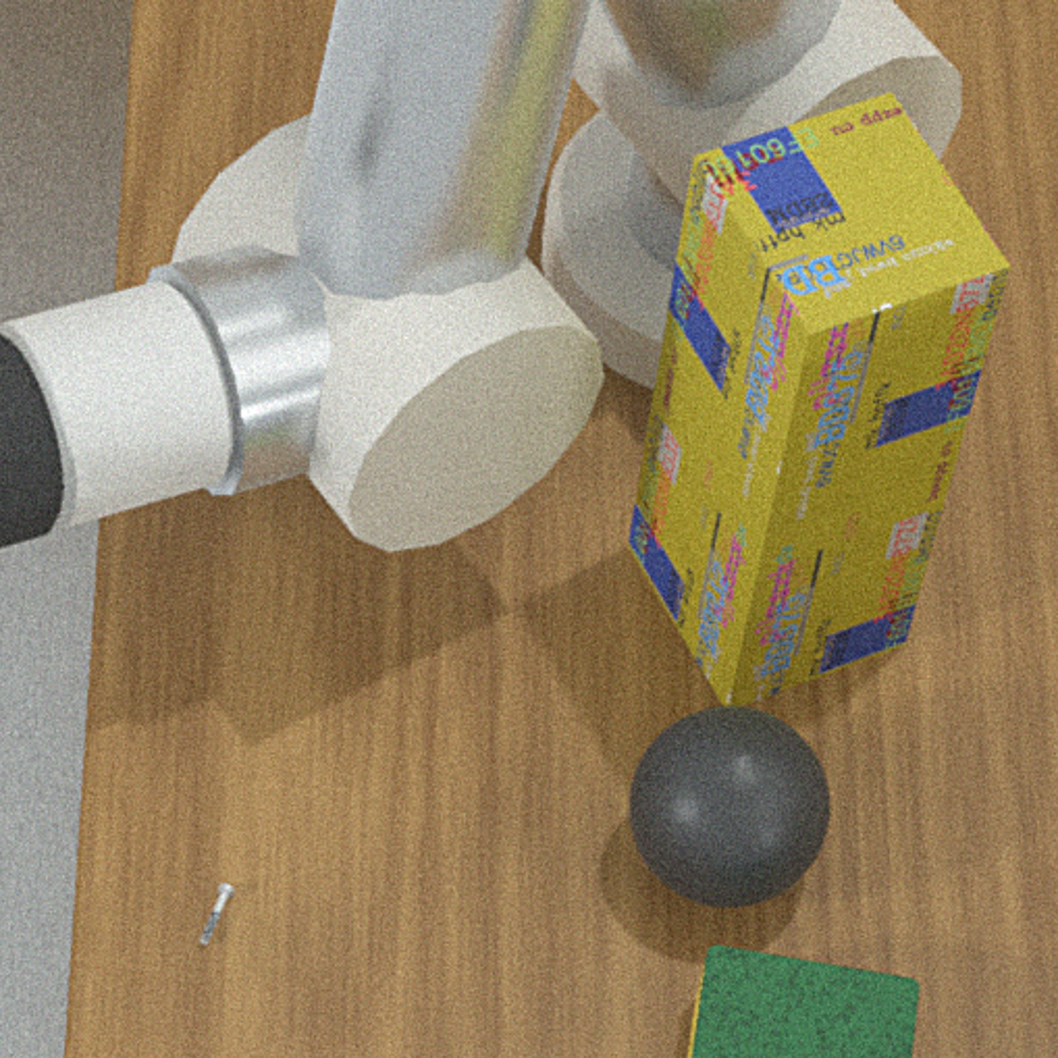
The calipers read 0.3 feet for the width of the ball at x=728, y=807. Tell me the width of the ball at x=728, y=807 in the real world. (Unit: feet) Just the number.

0.3

